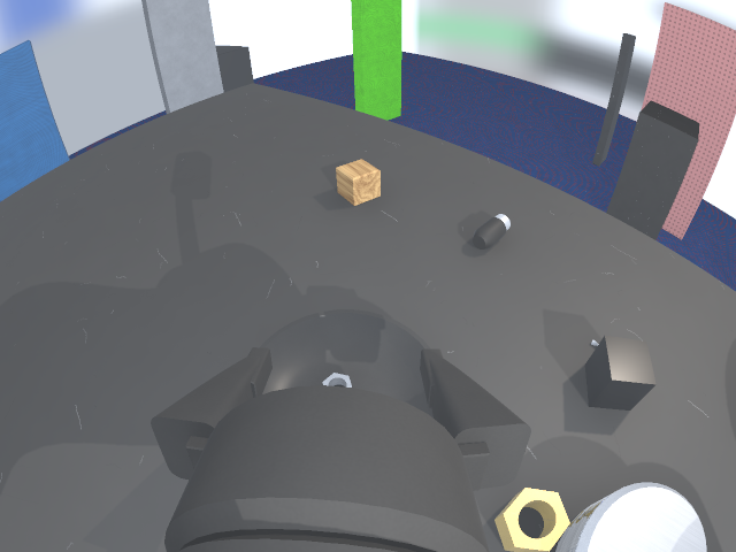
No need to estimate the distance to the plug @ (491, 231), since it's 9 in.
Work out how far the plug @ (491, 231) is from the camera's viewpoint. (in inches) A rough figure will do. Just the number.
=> 9
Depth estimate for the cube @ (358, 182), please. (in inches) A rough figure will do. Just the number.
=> 10
